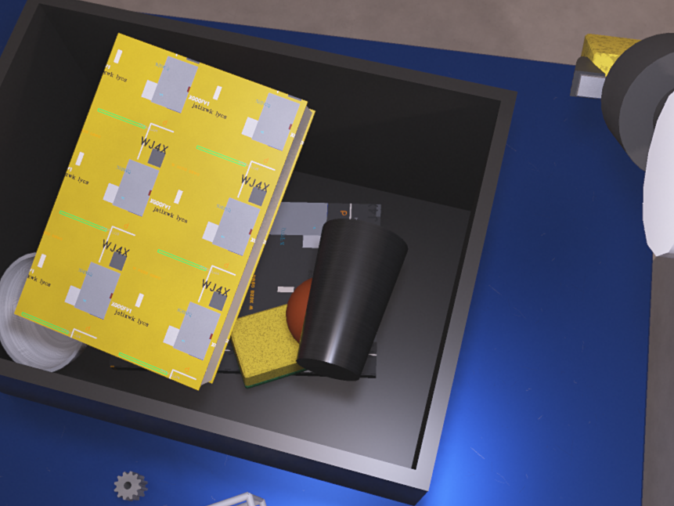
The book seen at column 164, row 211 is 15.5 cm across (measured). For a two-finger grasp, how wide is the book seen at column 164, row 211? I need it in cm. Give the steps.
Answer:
Real size ≈ 15.5 cm (your figure)
So the width is 15.5 cm.
